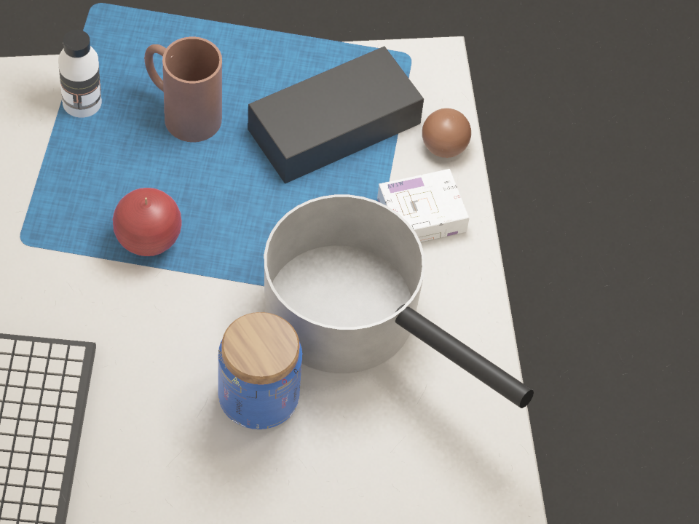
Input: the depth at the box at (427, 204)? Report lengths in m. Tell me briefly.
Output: Roughly 2.22 m from the viewpoint.
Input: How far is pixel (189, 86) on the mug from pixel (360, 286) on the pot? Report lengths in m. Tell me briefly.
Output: 0.29 m or so.
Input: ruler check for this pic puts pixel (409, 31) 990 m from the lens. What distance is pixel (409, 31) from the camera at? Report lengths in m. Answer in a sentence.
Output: About 3.22 m, going by the photo. Is 990 m a typo?
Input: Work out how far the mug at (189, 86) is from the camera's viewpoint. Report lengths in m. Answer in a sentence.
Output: It's 2.2 m away.
